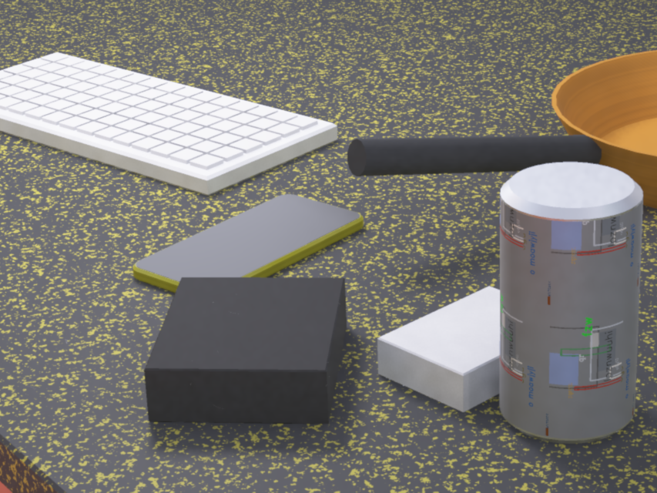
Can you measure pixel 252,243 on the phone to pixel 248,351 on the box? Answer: 18.9 cm
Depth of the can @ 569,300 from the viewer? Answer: 79.2 cm
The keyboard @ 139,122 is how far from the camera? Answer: 122.7 cm
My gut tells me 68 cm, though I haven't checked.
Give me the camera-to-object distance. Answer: 122.7 cm
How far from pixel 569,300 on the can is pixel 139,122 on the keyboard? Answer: 51.2 cm
